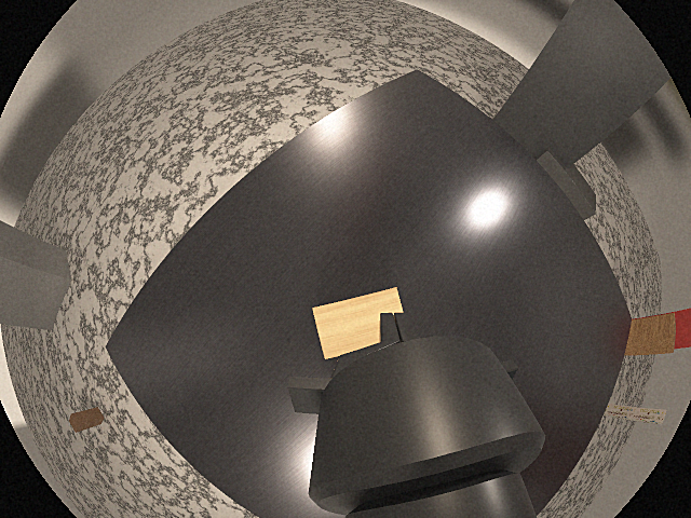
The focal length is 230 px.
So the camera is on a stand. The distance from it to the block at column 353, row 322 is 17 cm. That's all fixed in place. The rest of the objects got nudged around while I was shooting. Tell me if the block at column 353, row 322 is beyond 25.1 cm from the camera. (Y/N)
N

